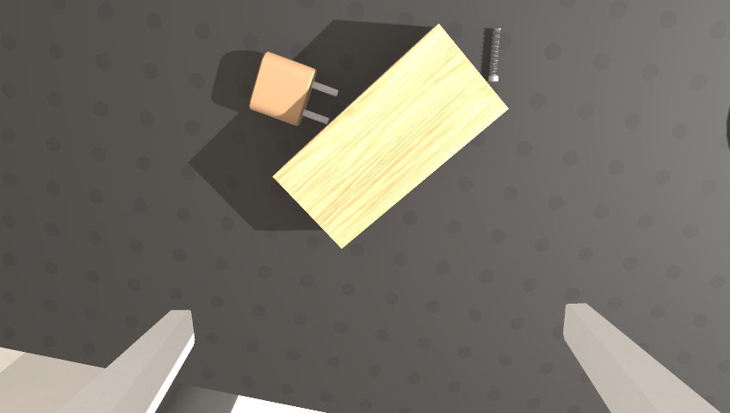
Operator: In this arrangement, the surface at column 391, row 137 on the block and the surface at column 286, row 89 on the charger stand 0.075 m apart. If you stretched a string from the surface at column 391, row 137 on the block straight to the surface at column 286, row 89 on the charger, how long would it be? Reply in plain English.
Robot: From what you told me, 0.075 m.
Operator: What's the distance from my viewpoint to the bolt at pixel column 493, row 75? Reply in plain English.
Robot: That's 0.332 m.
